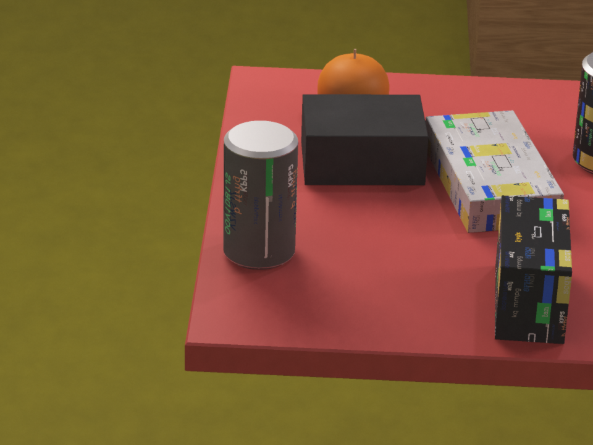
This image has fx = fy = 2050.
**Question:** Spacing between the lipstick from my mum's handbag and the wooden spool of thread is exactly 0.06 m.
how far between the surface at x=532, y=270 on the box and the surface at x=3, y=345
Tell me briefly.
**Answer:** The distance is about 1.44 m.

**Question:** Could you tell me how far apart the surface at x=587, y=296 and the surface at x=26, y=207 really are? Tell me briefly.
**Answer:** Roughly 1.68 m.

